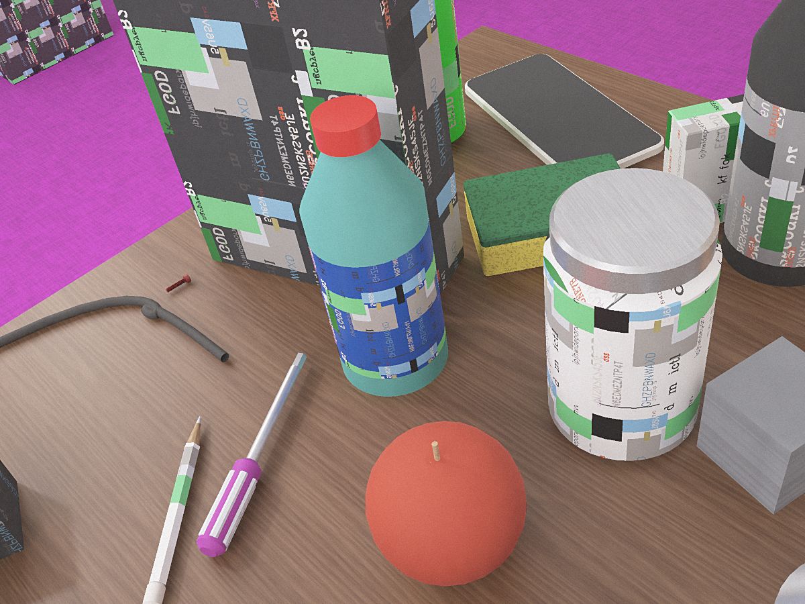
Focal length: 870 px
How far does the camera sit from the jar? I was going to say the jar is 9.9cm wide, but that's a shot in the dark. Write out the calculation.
Real span ≈ 7.1 cm
Edge pixels: (545, 314), (713, 314)
Span in the image = 713 − 545 = 168 px
Distance from the camera = focal length × real span ÷ span in the image = 870 × 7.1 ÷ 168 = 36.8 cm
